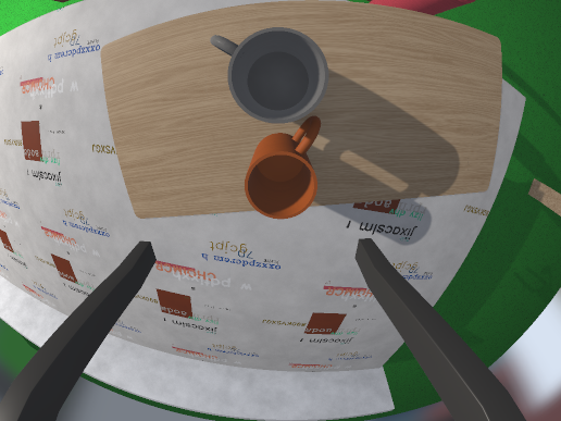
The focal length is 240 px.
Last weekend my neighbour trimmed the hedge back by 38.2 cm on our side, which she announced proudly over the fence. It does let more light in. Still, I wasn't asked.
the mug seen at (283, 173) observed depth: 30.6 cm
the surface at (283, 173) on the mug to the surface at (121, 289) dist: 24.9 cm
